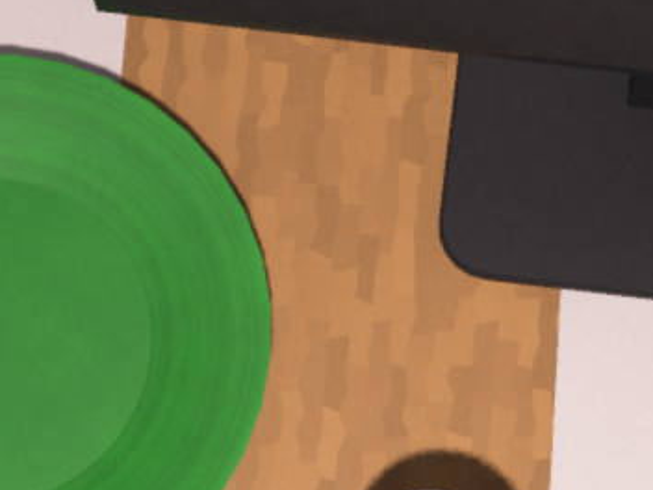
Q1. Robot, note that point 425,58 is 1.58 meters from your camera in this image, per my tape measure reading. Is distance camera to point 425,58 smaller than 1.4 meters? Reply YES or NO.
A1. NO

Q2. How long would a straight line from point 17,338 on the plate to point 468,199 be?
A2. I get 0.27 meters.

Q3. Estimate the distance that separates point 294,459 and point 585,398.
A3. I get 0.17 meters.

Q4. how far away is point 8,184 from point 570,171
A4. It comes to 0.33 meters.

